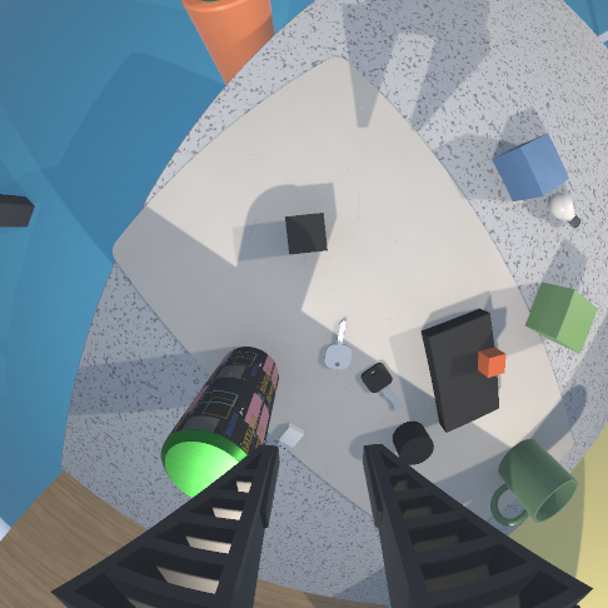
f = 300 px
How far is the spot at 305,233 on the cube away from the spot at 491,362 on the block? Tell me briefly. About 186 millimetres apart.
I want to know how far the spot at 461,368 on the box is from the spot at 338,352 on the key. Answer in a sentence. They're about 112 millimetres apart.
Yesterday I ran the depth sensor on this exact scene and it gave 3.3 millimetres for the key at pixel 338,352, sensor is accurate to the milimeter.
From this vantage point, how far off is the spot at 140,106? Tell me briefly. Looks like 882 millimetres.
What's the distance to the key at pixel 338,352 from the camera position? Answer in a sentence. That 3.3 millimetres doesn't fit this picture. I'd estimate 250 millimetres.
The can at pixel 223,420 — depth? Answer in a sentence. The can at pixel 223,420 sits about 138 millimetres away.
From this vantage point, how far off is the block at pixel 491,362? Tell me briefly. Estimated at 214 millimetres.
